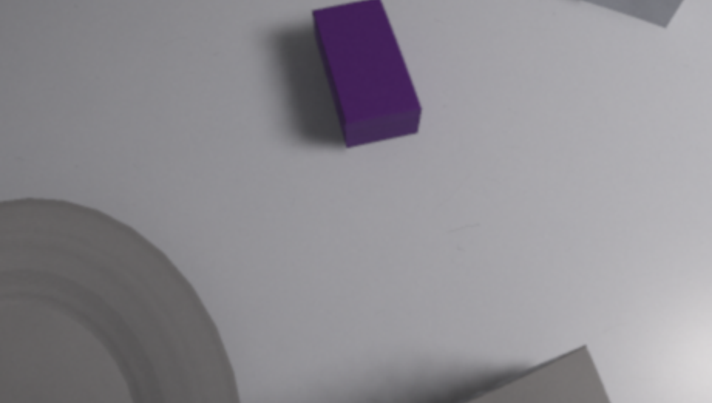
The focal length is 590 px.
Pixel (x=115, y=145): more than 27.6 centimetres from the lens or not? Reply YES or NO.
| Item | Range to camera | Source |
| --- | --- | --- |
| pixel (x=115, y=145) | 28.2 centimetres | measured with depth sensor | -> YES.
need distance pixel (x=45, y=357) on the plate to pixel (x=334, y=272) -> Approx. 14 centimetres.
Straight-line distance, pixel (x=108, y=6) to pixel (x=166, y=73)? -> Approx. 7.1 centimetres.
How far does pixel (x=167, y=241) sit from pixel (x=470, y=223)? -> Approx. 14 centimetres.
